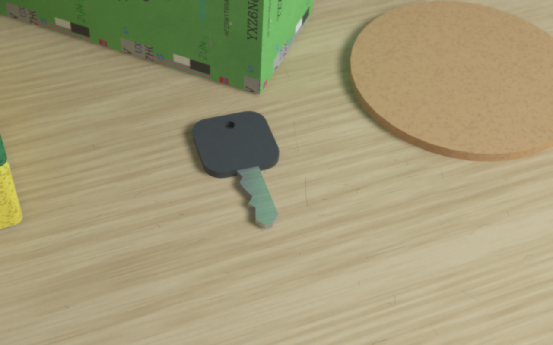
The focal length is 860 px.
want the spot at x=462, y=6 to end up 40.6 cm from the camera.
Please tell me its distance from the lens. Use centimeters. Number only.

35.6

